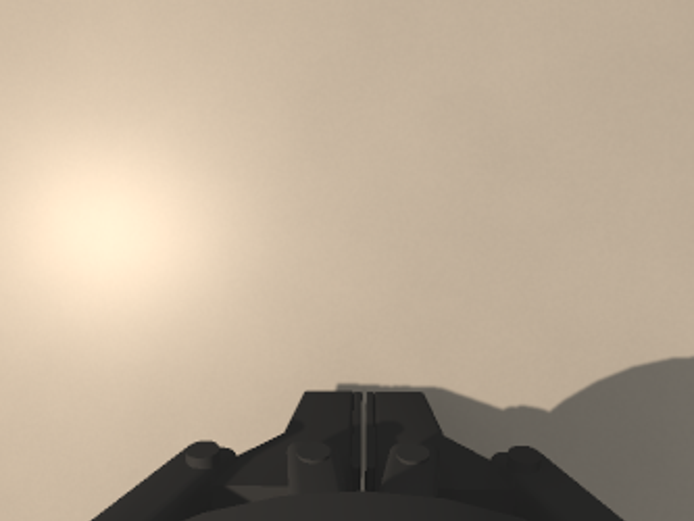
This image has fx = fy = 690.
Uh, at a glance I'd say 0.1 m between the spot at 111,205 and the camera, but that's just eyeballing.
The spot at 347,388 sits 0.124 m from the camera.
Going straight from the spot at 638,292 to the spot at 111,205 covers 0.096 m.
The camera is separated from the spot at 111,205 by 0.13 m.
